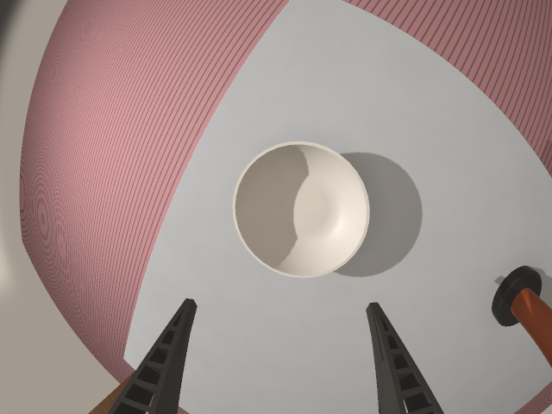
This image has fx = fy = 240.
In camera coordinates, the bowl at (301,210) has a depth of 10.1 inches.
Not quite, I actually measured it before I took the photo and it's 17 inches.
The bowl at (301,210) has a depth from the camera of 17 inches.
